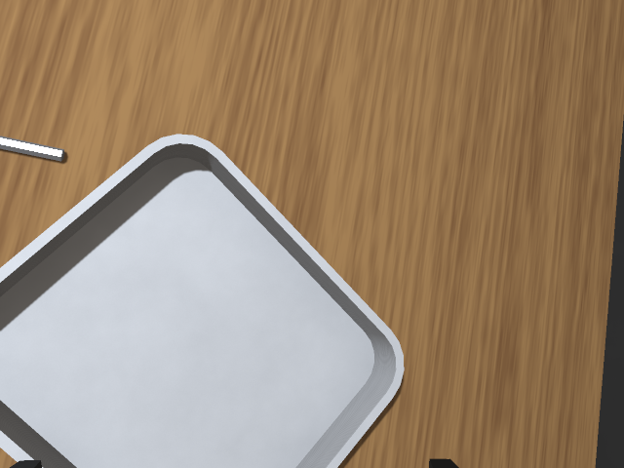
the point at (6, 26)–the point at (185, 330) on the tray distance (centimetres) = 26
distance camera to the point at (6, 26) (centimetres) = 37
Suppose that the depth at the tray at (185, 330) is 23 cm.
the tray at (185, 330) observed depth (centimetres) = 23
